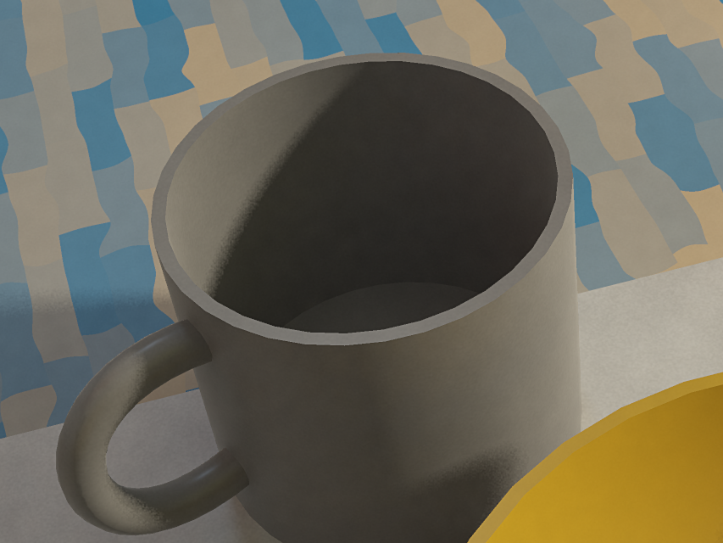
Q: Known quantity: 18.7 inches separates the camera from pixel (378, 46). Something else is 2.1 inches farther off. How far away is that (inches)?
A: Going by the figure you gave, it's 20.8 inches.
